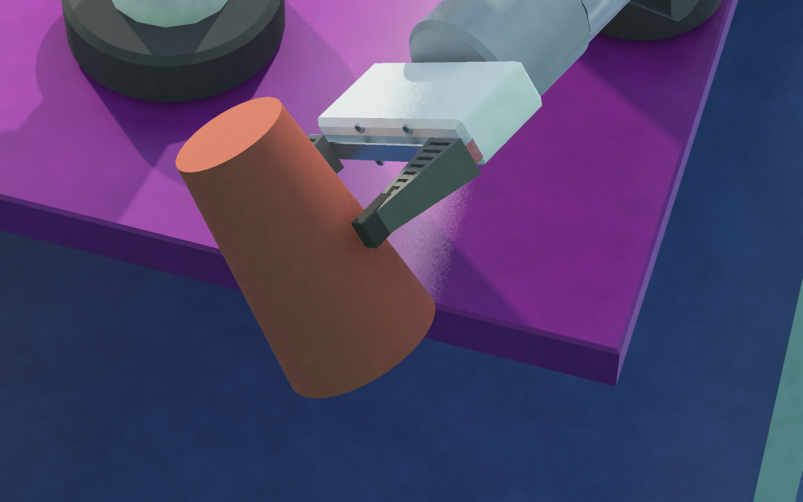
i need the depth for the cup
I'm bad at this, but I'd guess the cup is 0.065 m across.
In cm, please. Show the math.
Actual span ≈ 6.1 cm
Edge pixels: (241, 289), (357, 202)
Span in the image = √((357 - 241)² + (289 - 202)²) = 145 px
Focal length ≈ 2320 px
Distance = focal length · actual span / span in the image = 2320 · 6.1 / 145 = 97.6 cm
